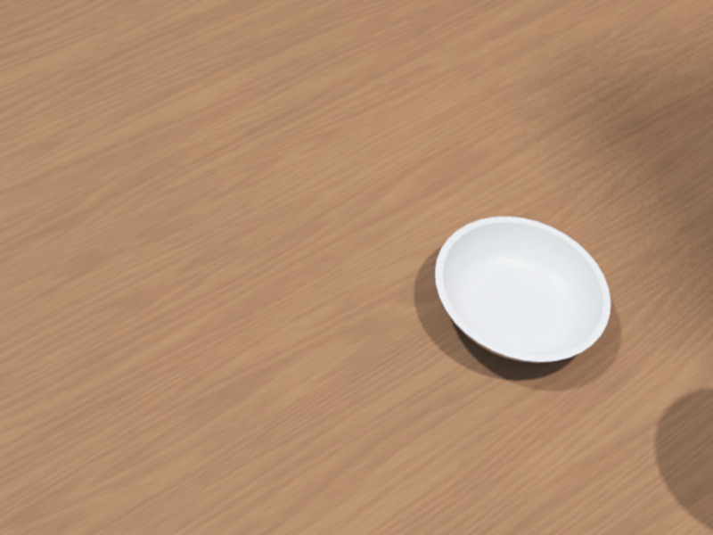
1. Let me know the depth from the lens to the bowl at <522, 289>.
Approx. 0.642 m.
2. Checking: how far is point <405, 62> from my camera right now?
Approx. 0.724 m.
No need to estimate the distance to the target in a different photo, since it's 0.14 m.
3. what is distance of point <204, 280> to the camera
Approx. 0.617 m.
